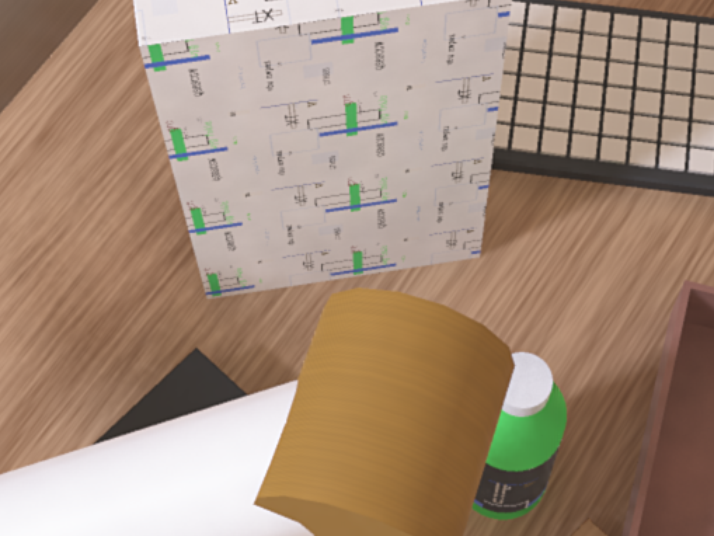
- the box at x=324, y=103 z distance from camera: 80.3 cm.
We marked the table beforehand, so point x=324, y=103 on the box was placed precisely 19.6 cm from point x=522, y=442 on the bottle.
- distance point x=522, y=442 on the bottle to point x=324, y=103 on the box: 19.6 cm.
